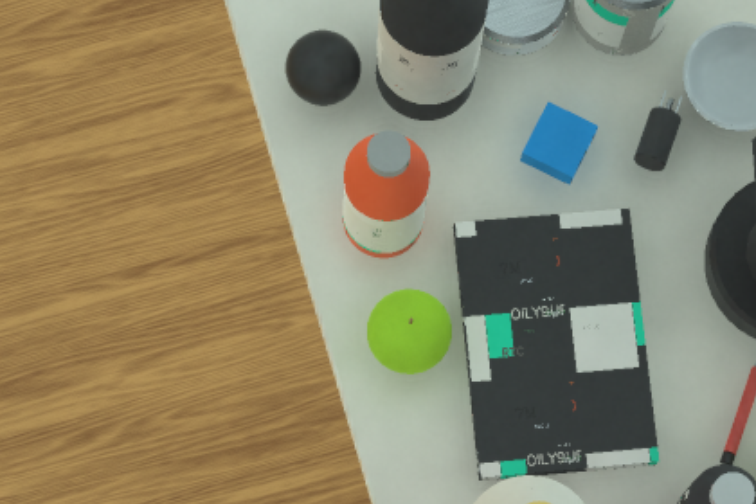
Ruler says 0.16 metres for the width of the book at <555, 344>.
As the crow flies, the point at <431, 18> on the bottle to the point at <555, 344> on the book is 0.34 metres.
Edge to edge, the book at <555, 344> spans 0.16 metres.
